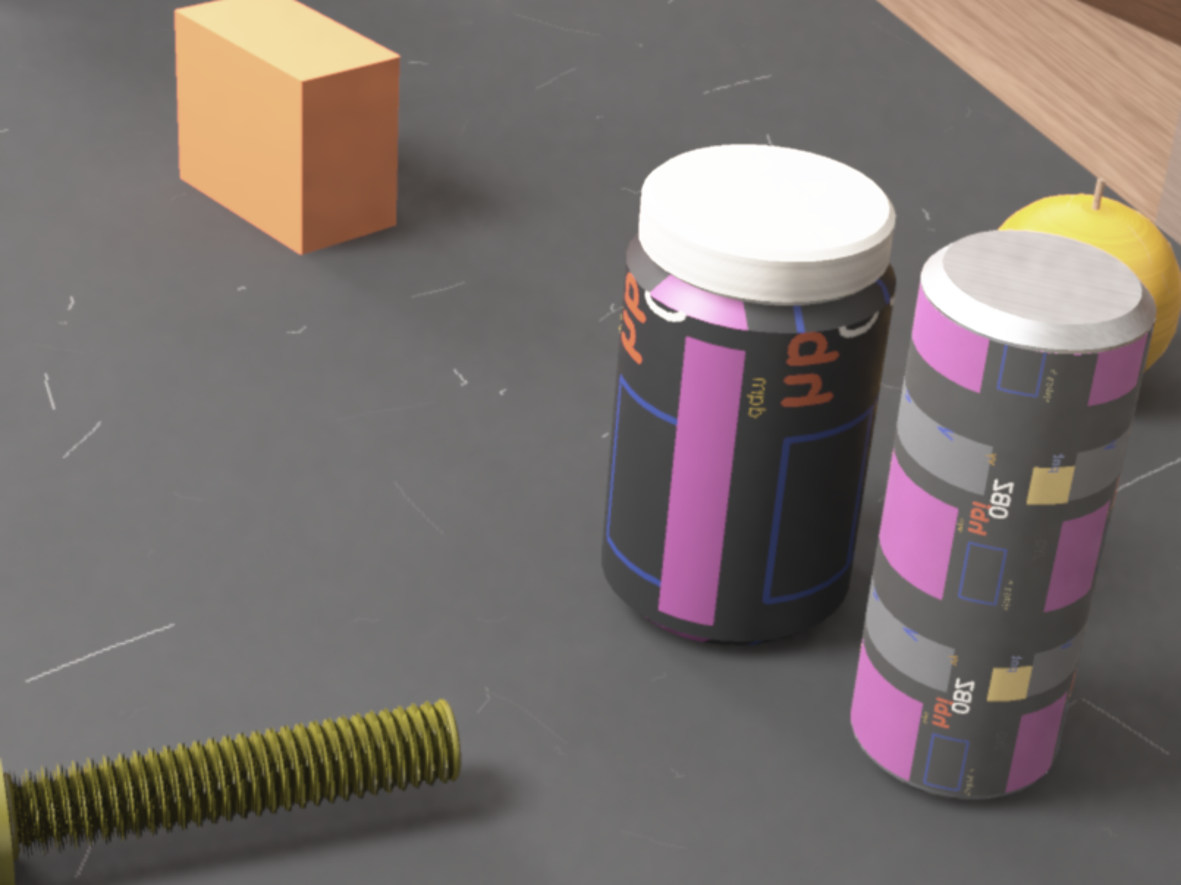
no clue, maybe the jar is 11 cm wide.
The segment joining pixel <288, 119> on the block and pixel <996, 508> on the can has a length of 33.6 cm.
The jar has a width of 6.7 cm.
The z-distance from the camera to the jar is 52.8 cm.
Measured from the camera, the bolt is 48 cm away.
